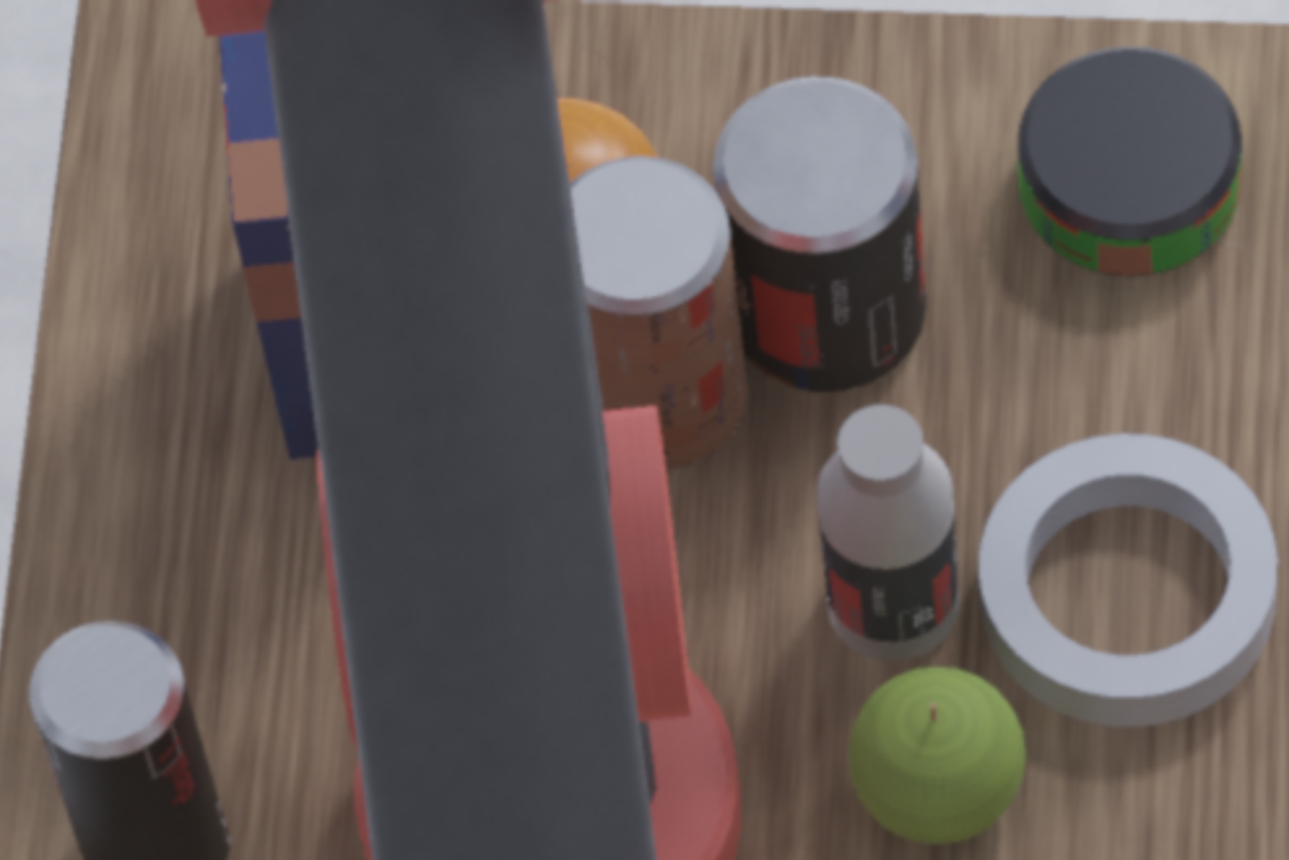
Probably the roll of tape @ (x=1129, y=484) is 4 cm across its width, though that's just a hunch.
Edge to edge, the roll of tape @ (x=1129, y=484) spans 11 cm.
